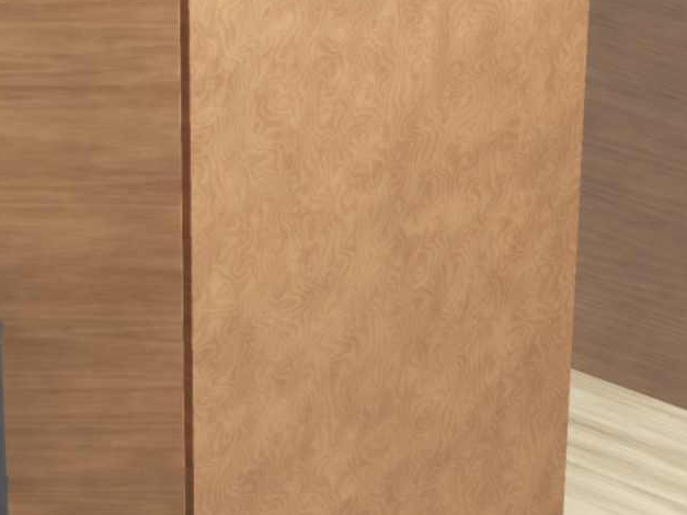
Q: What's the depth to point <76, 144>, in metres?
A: 1.84 m
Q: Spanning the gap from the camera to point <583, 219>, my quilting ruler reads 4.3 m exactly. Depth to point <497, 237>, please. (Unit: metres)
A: 2.1 m
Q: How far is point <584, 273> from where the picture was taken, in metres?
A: 4.21 m
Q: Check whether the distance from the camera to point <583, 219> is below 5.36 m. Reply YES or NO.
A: YES
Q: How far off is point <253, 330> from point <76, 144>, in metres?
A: 0.16 m
